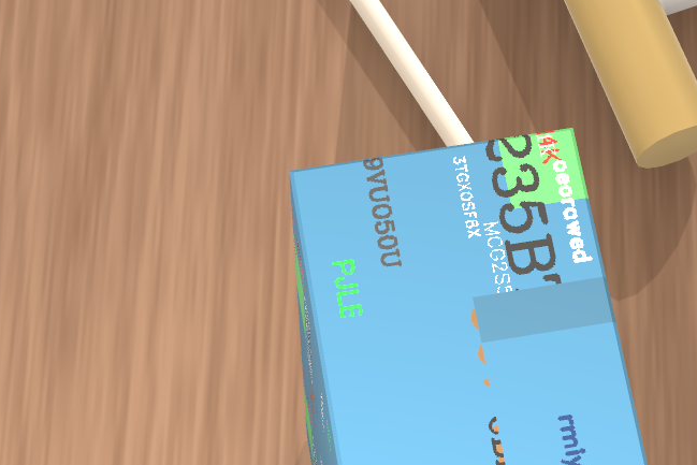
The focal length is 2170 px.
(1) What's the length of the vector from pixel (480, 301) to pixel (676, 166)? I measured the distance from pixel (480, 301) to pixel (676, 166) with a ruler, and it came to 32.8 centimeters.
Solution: 32.8 centimeters.
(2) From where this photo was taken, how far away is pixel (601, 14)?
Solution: 86.9 centimeters.
